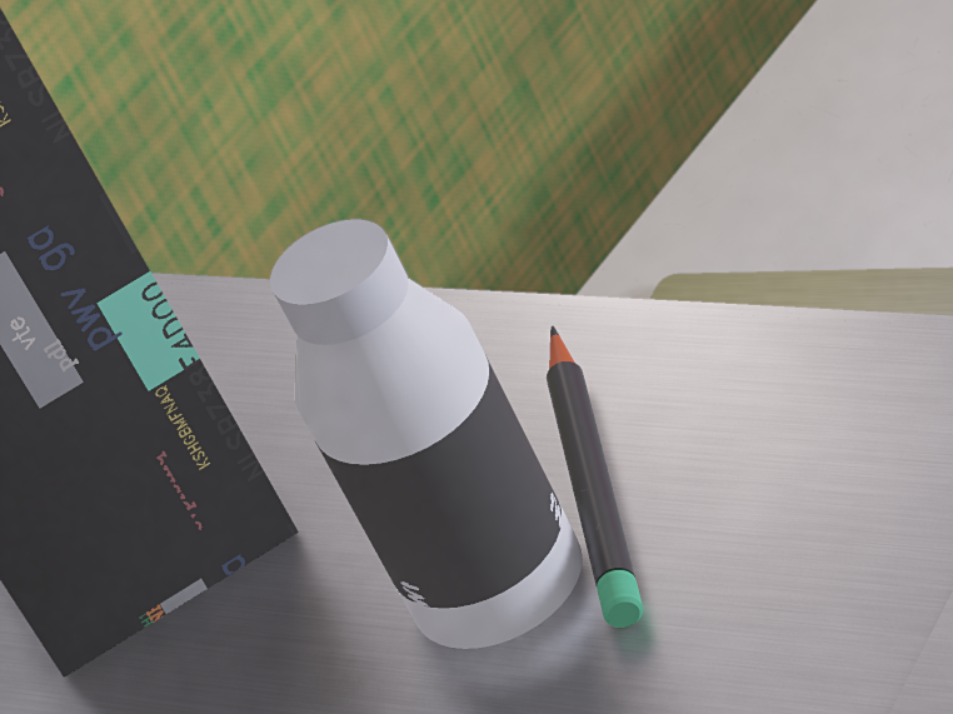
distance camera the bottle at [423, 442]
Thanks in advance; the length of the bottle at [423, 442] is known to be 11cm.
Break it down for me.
Real size = 11.0 cm, as given
Endpoints: (313, 230), (522, 633)
Apparent size = √((522 − 313)² + (633 − 230)²) = 454 px
Focal length ≈ 3660 px
Distance from the camera = focal length × real size ÷ apparent size = 3660 × 11.0 ÷ 454 = 88.7 cm
